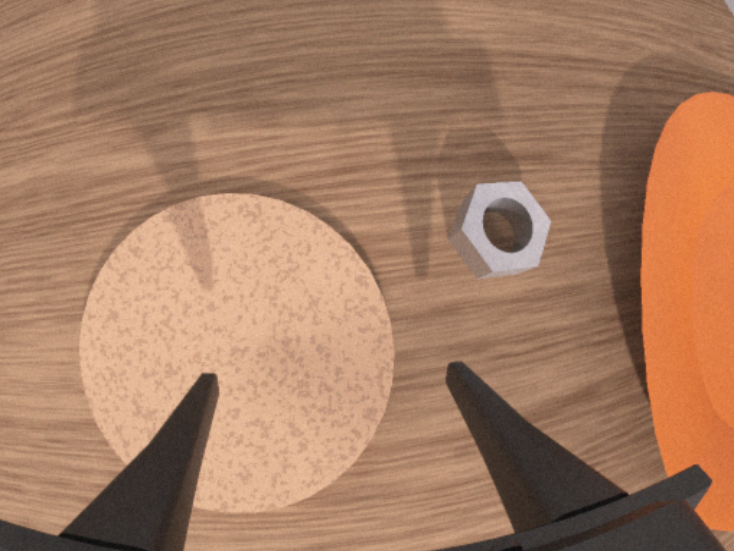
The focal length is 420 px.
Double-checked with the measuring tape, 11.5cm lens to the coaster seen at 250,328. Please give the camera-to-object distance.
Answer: I'll go with the given 11.5cm.
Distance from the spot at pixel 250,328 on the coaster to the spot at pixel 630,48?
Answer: It comes to 20.3cm.
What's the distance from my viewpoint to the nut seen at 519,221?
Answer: The depth is 12.5cm.
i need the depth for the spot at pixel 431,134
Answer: 13.4cm.
